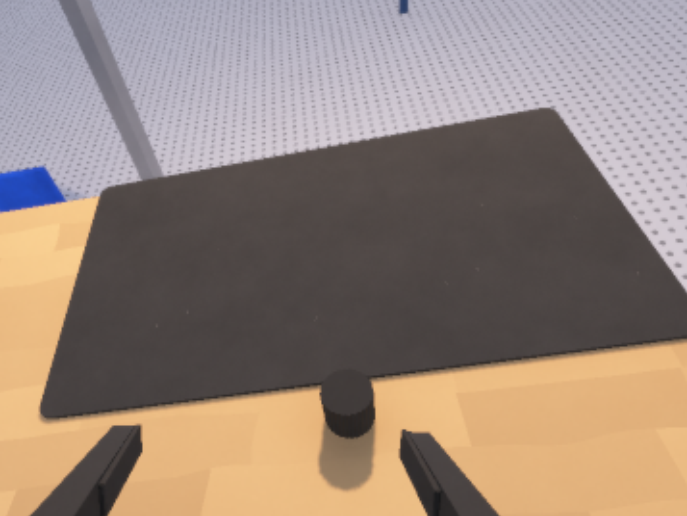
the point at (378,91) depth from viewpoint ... 93.7 inches
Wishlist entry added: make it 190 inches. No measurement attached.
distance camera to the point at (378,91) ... 93.7 inches
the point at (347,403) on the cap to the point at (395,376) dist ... 2 inches
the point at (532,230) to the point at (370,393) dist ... 7.1 inches
